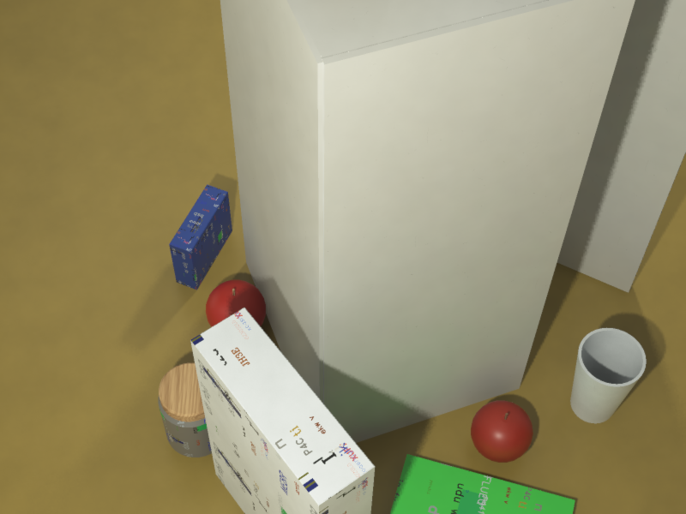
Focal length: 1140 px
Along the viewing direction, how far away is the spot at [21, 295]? 127.9 cm
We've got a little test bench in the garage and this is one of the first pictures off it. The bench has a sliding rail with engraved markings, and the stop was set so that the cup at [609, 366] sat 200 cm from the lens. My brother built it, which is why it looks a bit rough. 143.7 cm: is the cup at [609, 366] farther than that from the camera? yes
